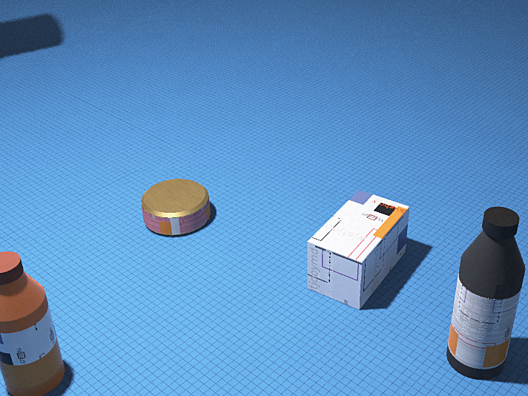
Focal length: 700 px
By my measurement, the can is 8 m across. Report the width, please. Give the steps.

8 m can't be right, so I'll go by the picture.
Depth ≈ 87.3 cm
Edges: (142, 210), (209, 204)
Size in pixels = sqrt((209 - 142)^2 + (210 - 204)^2) = 67 px
Actual size = depth * size in pixels / focal length = 87.3 * 67 / 700 = 8.4 cm
